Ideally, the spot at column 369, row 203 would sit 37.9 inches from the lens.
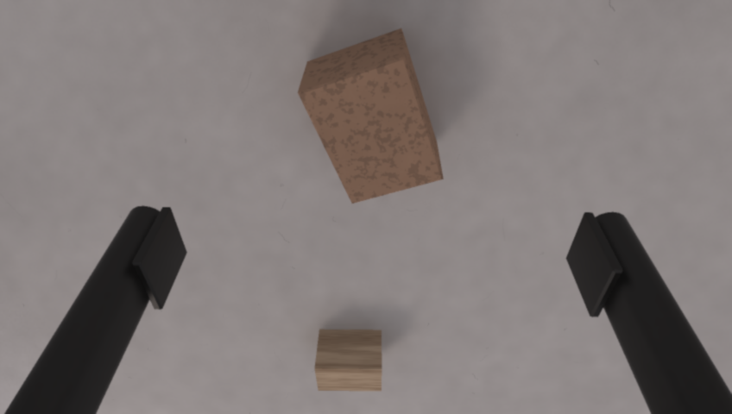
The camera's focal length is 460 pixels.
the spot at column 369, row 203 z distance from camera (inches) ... 10.7
